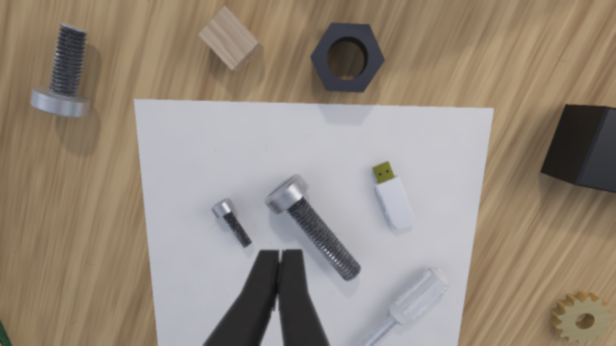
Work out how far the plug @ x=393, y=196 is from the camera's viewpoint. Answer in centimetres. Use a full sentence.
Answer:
The depth of the plug @ x=393, y=196 is 22.8 cm.
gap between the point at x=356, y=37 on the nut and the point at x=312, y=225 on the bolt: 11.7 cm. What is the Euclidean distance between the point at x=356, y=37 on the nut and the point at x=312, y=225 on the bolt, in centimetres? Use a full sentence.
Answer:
The segment joining the point at x=356, y=37 on the nut and the point at x=312, y=225 on the bolt has a length of 11.7 cm.
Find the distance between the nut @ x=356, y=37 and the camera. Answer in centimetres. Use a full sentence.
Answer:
The camera is separated from the nut @ x=356, y=37 by 19 cm.
